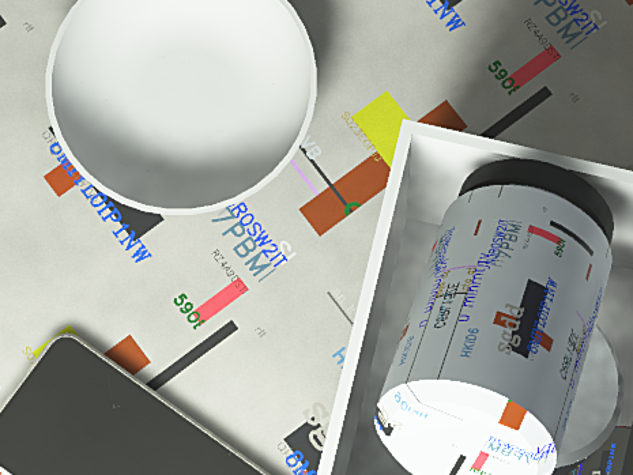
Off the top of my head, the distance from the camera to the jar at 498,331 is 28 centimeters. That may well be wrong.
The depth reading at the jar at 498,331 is 80 centimeters.
